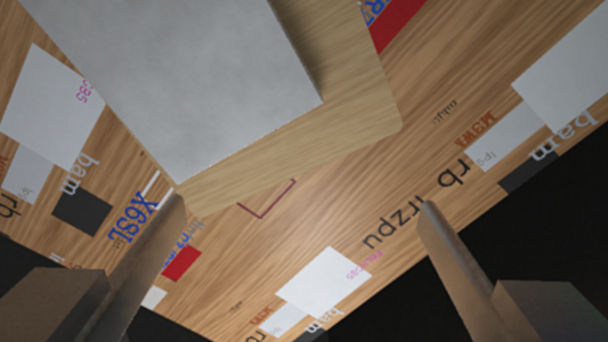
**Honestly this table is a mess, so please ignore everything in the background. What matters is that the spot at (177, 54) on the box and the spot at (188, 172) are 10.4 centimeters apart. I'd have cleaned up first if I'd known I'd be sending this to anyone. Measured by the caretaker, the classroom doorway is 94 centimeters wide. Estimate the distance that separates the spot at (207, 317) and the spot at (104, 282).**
40.7 centimeters

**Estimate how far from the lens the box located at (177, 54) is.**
23.8 centimeters

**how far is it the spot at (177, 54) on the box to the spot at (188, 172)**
10.4 centimeters

